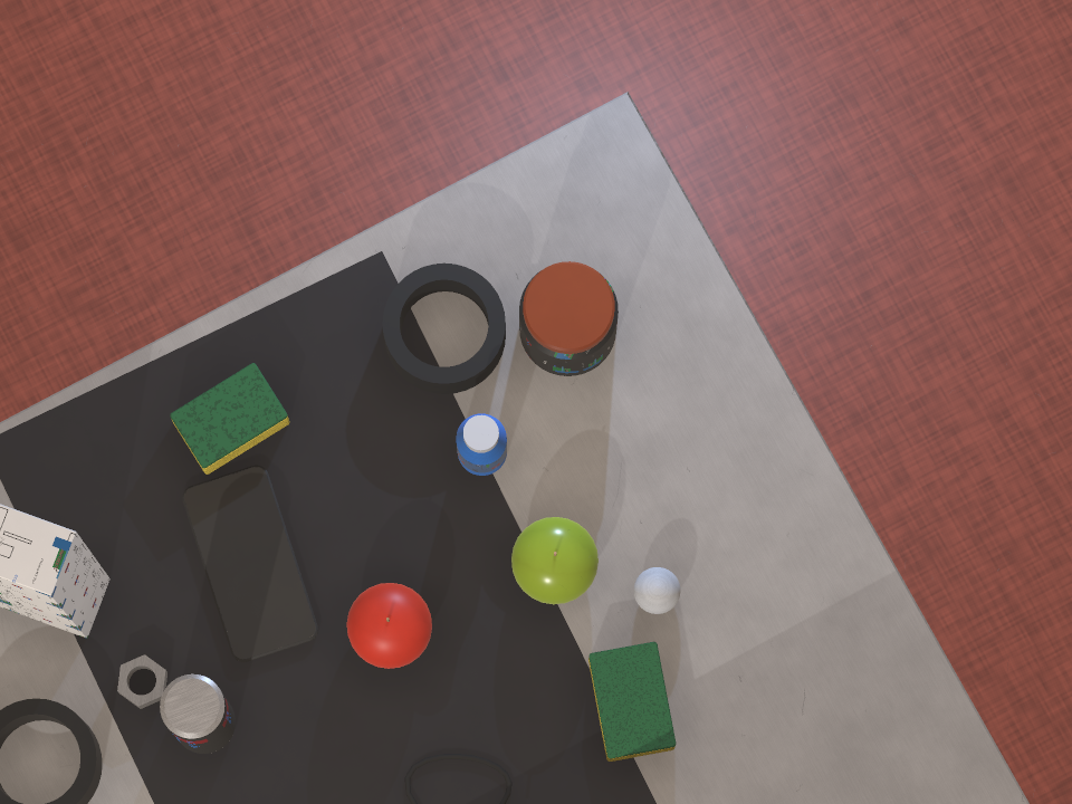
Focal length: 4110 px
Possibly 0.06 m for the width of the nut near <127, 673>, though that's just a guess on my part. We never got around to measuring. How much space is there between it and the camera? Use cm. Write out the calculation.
Actual size ≈ 4.2 cm
Endpoints: (121, 666), (161, 695)
Apparent size = √((161 − 121)² + (695 − 666)²) = 49 px
Depth = focal length × actual size ÷ apparent size = 4110 × 4.2 ÷ 49 = 352.3 cm
